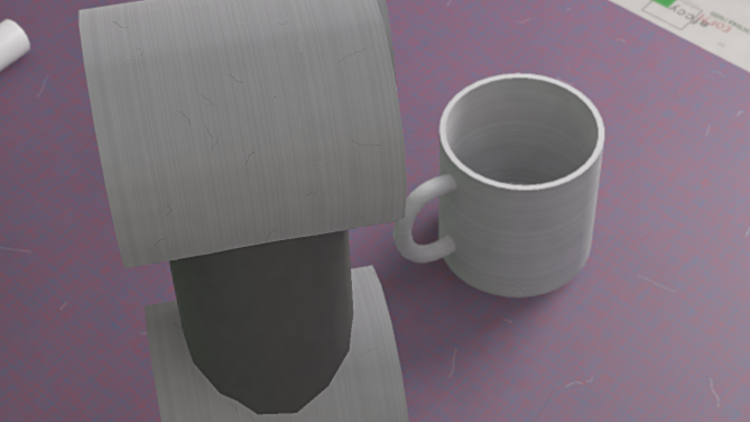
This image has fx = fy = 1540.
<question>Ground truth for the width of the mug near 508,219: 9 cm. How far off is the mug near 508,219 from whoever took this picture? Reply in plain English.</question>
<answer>78.5 cm from the camera.</answer>
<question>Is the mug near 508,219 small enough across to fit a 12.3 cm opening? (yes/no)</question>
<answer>Yes.</answer>
